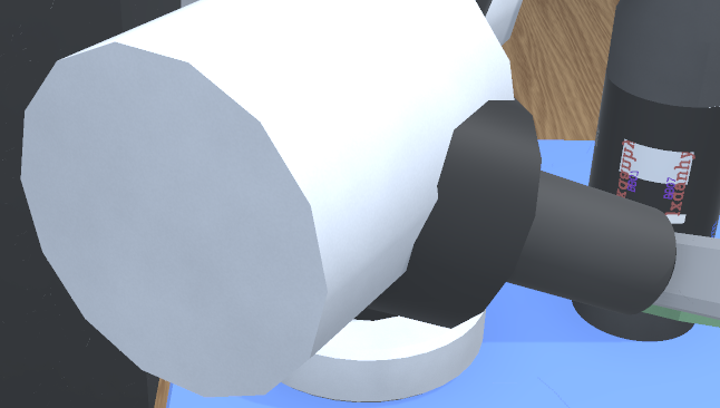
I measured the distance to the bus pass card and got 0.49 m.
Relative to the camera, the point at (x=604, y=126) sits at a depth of 0.628 m.
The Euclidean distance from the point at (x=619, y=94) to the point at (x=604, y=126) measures 0.025 m.
